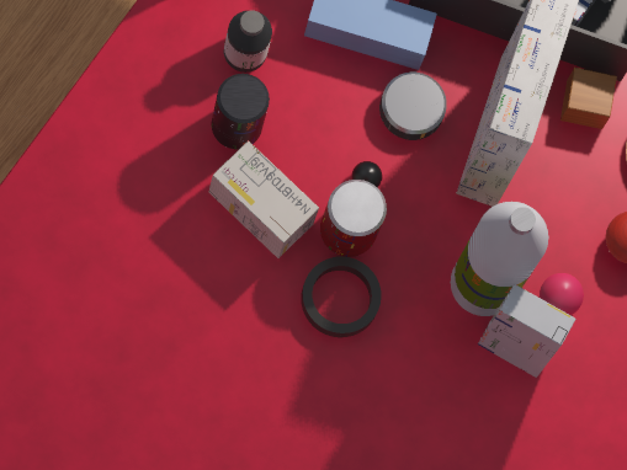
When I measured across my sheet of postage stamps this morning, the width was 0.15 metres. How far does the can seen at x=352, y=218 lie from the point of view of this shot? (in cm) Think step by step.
Physical span ≈ 7.2 cm
Edge pixels: (327, 207), (380, 230)
Span in pixels = √((380 − 327)² + (230 − 207)²) = 58 px
Focal length ≈ 2970 px
Distance from the camera = focal length × physical span / span in pixels = 2970 × 7.2 / 58 = 368.7 cm
